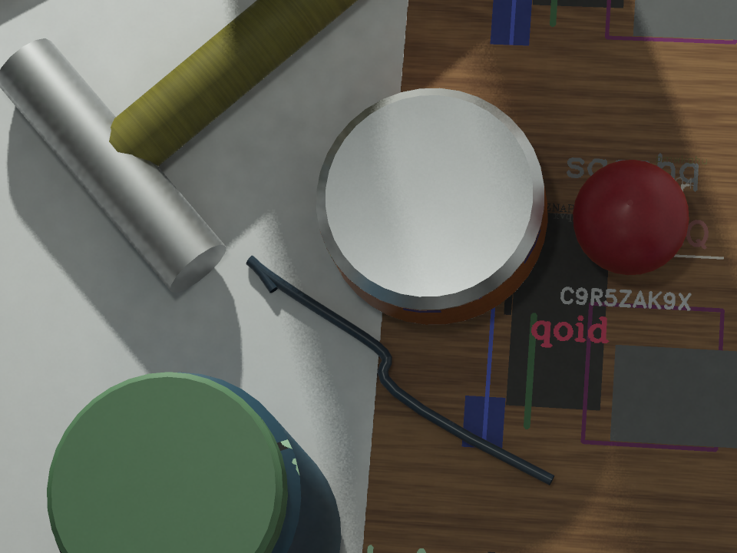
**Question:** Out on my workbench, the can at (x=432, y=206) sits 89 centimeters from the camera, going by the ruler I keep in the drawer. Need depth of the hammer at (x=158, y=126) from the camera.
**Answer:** The depth is 92.1 centimeters.

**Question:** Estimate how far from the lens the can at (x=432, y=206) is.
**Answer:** The depth is 89 centimeters.

